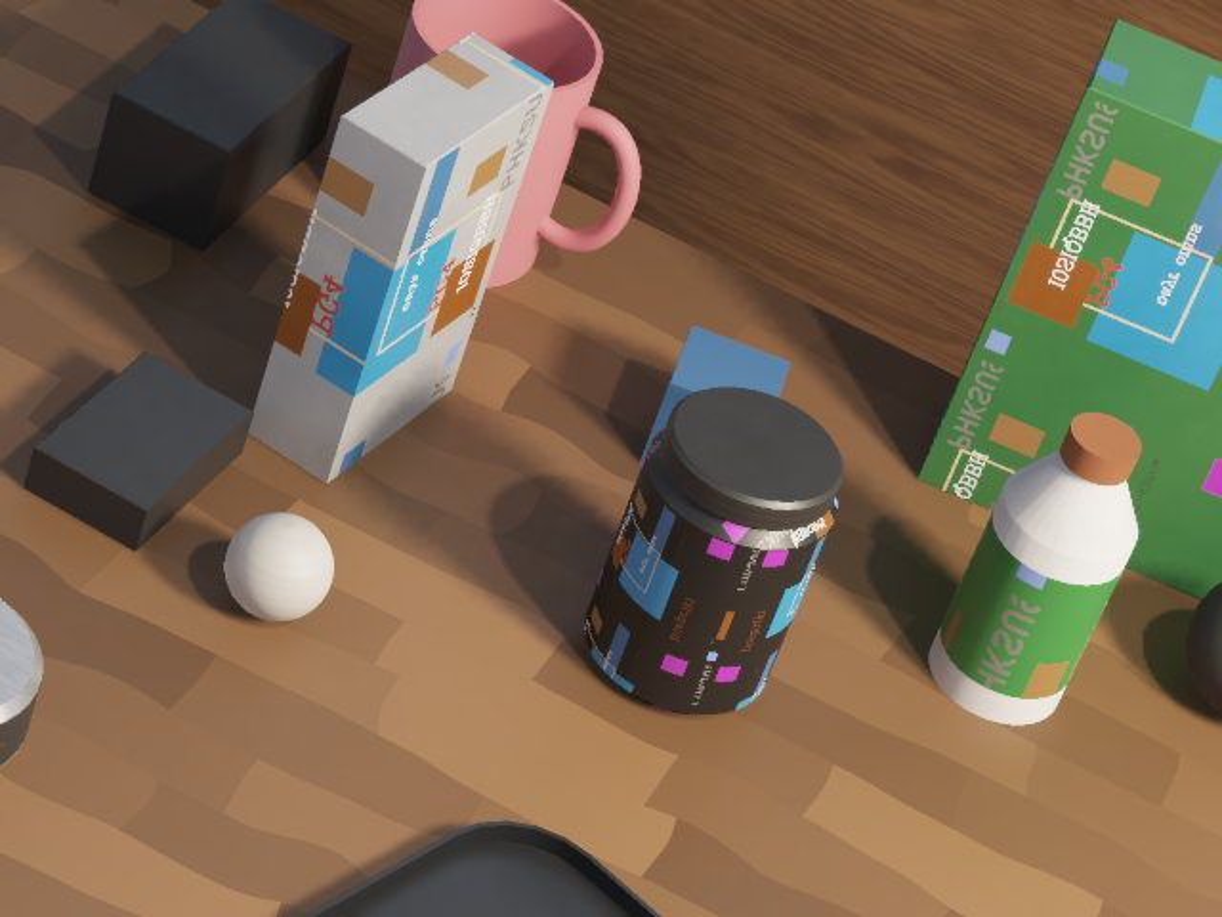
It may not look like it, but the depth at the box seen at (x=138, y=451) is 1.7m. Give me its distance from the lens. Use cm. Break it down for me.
Depth ≈ 170.0 cm (from the question)
No estimate is needed, so the answer is 170.0 cm.
